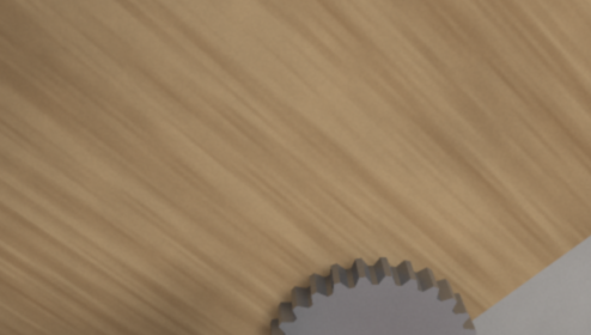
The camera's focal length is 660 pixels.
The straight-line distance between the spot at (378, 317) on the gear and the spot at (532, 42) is 8 cm.
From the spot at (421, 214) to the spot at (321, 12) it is 6 cm.
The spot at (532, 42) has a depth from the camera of 14 cm.
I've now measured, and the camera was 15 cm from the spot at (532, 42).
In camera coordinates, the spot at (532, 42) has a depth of 15 cm.
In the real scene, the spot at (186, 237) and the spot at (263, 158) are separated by 3 cm, point to point.
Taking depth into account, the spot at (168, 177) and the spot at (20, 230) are 4 cm apart.
